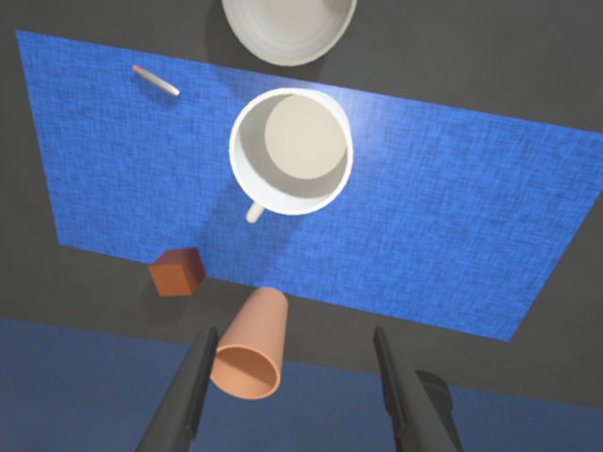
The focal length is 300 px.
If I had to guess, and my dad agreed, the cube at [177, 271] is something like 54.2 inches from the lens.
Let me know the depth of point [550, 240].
roughly 12.3 inches

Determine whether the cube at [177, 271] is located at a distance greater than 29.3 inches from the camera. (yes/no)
no

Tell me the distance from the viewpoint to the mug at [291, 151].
roughly 12.1 inches

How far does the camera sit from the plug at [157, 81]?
roughly 11.4 inches

